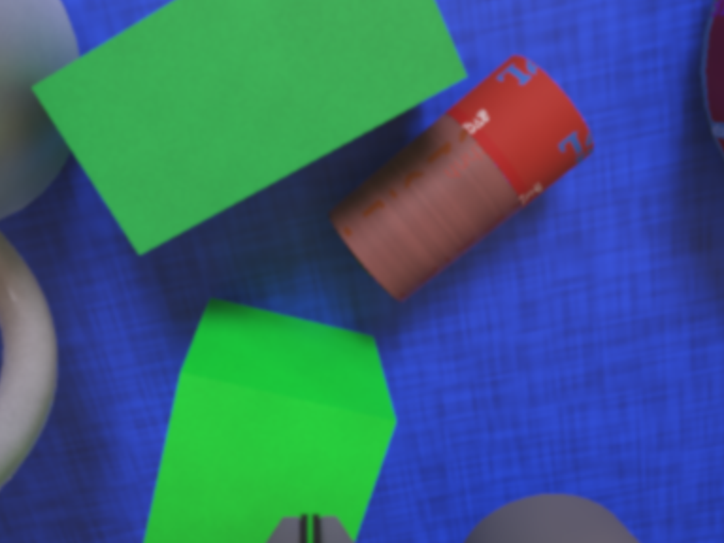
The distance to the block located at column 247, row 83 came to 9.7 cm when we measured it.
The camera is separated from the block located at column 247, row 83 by 9.7 cm.
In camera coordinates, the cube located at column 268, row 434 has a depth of 11.1 cm.
